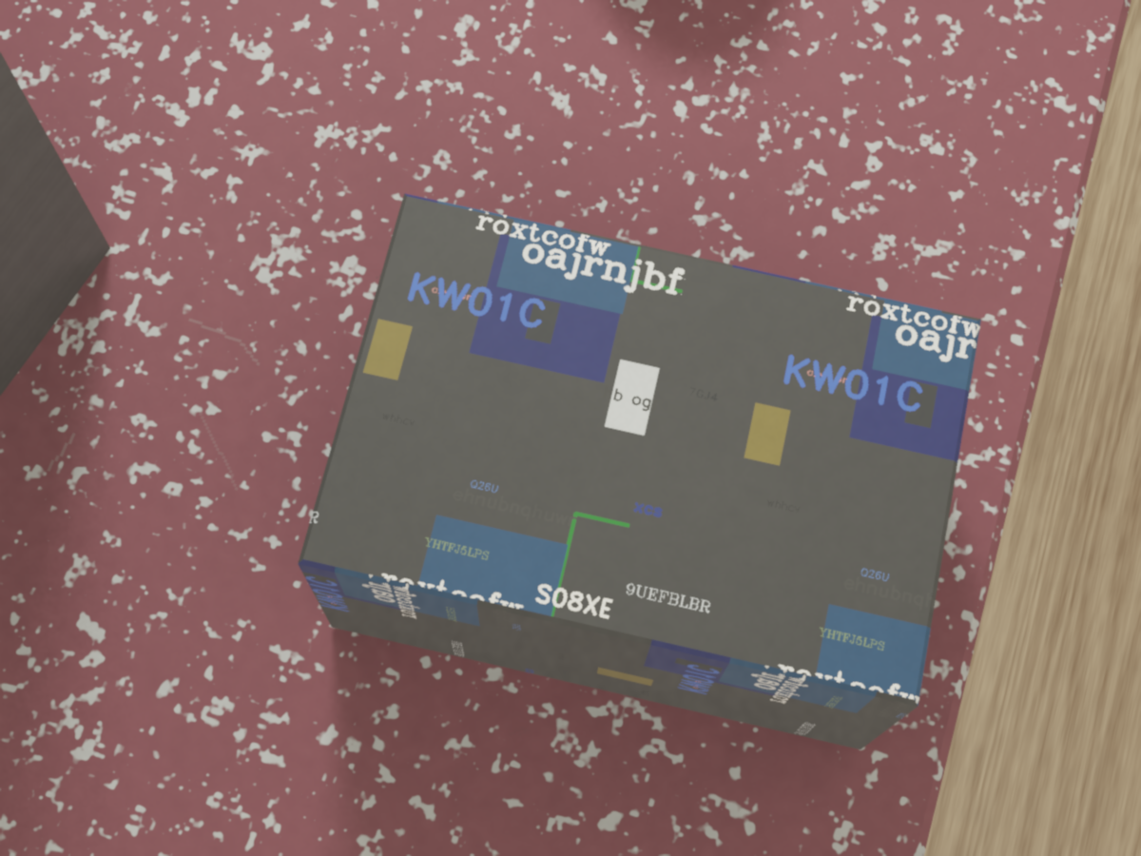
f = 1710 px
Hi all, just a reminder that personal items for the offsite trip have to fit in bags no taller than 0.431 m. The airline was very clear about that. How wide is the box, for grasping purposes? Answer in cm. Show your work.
Distance from the camera ≈ 28.6 cm
Edges: (342, 407), (944, 539)
Size in the image = √((944 - 342)² + (539 - 407)²) = 616 px
Physical size = distance from the camera × size in the image / focal length = 28.6 × 616 / 1710 = 10.3 cm
